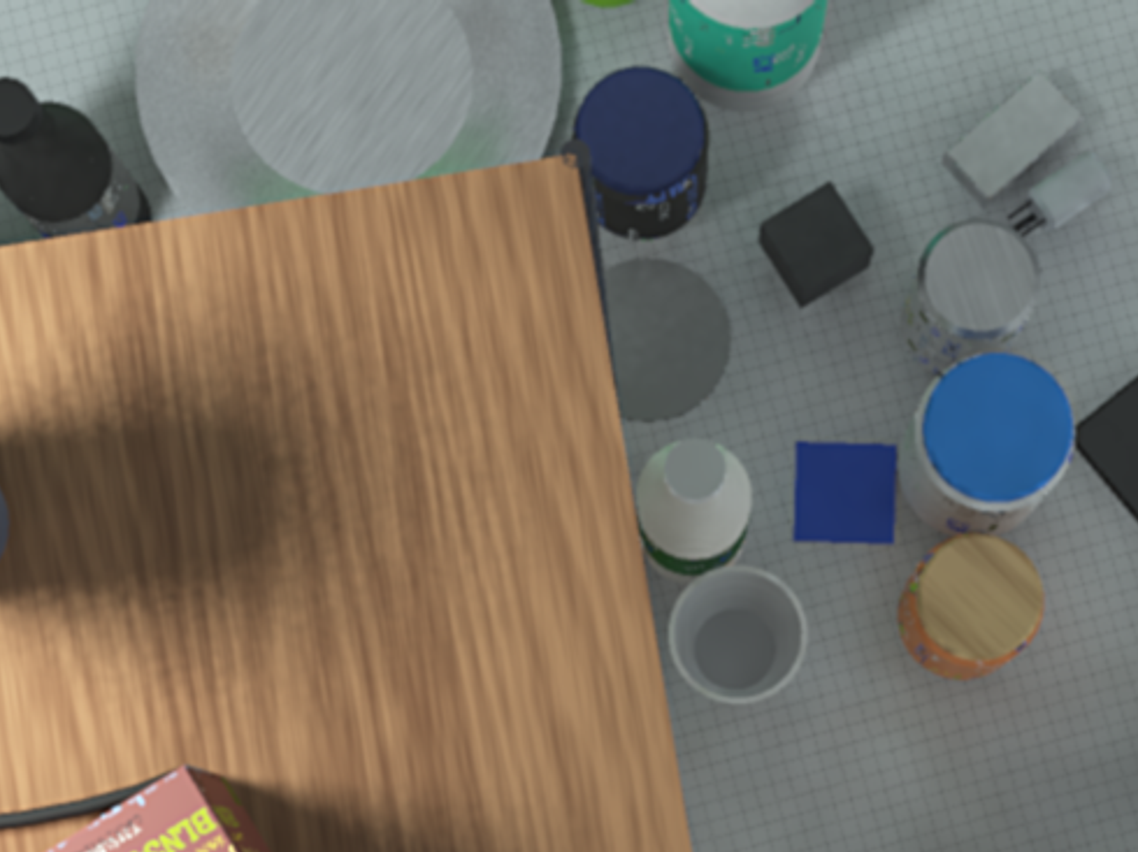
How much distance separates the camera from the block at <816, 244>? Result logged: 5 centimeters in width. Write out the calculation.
Real size ≈ 5.0 cm (as stated)
Edge pixels: (775, 270), (854, 220)
Apparent size = √((854 − 775)² + (270 − 220)²) = 93 px
Focal length ≈ 2800 px
Distance = focal length × real size ÷ apparent size = 2800 × 5.0 ÷ 93 = 150.5 cm
